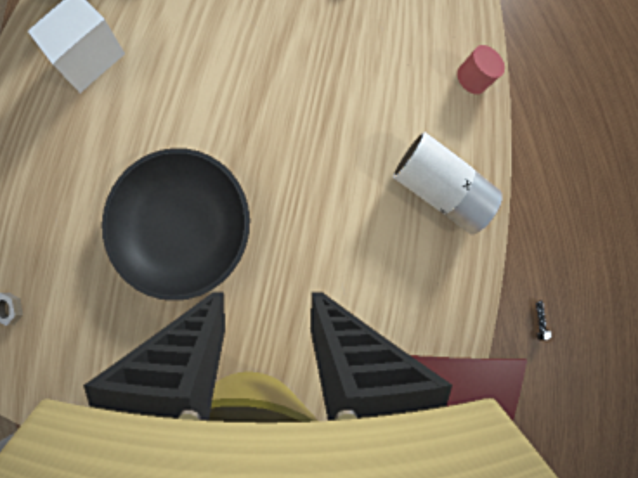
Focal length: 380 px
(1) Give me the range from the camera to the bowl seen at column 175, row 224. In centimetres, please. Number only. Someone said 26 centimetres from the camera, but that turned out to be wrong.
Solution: 21
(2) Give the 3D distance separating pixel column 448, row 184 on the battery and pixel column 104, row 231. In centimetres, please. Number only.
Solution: 19
